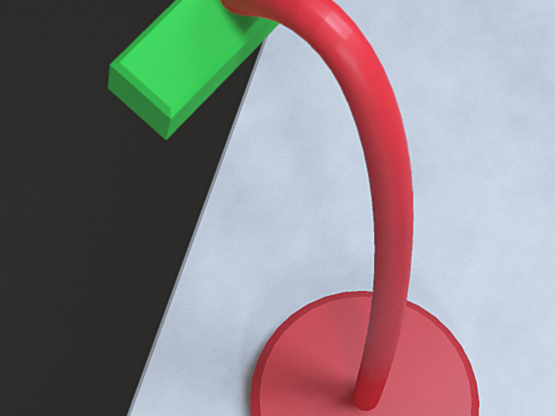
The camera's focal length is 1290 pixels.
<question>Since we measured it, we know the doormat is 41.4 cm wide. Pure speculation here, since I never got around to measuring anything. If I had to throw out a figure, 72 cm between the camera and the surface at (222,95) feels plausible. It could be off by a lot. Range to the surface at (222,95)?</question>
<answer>~172.1 cm</answer>
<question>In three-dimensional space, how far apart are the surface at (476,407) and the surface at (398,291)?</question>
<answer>~20.2 cm</answer>
